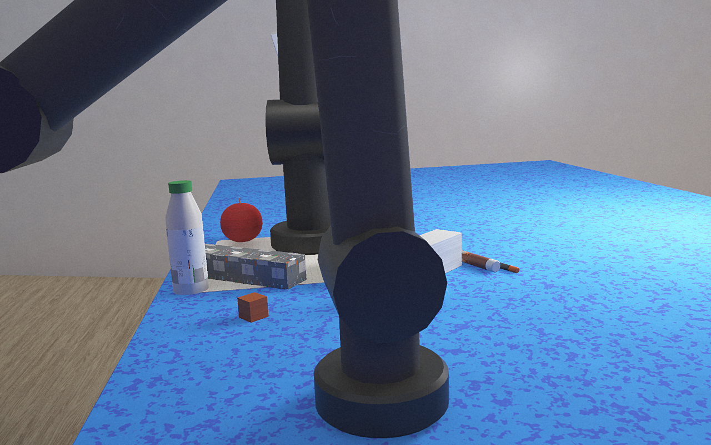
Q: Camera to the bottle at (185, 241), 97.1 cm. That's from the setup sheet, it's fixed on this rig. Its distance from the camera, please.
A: The bottle at (185, 241) has a depth from the camera of 97.1 cm.
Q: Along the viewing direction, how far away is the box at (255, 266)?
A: Along the camera's viewing axis, the box at (255, 266) is 101.5 cm out.
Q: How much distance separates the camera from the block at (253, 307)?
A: The distance between the lens and the block at (253, 307) is 85.9 cm.
